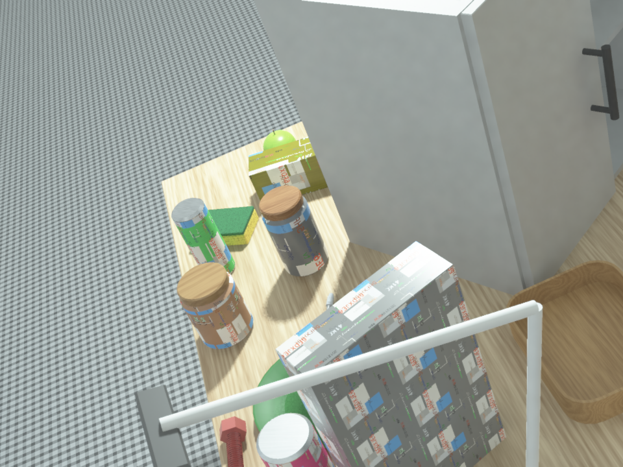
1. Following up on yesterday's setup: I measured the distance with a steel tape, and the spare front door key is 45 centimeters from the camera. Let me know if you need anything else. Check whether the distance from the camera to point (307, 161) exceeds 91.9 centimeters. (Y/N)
Y
